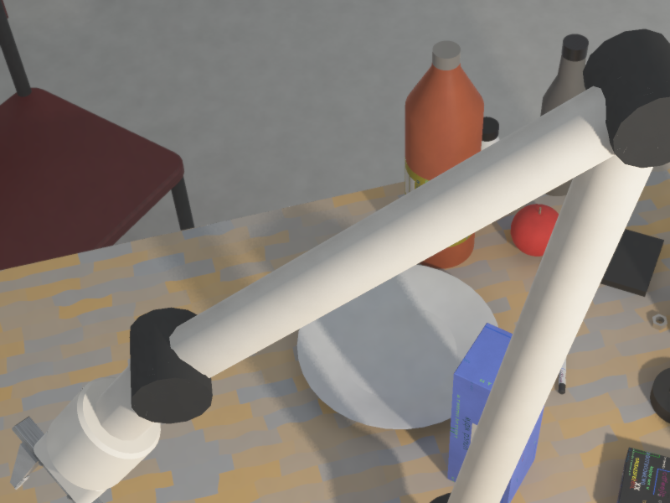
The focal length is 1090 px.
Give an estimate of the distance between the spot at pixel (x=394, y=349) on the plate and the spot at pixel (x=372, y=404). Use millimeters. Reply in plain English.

It comes to 84 mm.

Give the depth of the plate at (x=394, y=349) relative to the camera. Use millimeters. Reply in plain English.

The plate at (x=394, y=349) sits about 1286 mm away.

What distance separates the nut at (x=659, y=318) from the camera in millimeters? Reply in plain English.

1296 mm, roughly.

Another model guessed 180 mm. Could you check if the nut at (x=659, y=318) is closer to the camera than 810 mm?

no

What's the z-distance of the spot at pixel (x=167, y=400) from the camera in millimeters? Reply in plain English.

Depth: 741 mm.

